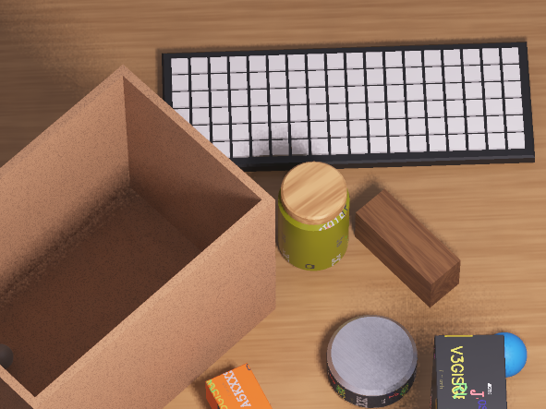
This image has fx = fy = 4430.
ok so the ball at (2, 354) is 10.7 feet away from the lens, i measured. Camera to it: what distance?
10.7 feet

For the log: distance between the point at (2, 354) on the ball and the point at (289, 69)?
1.1 feet

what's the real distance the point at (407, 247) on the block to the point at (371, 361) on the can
0.3 feet

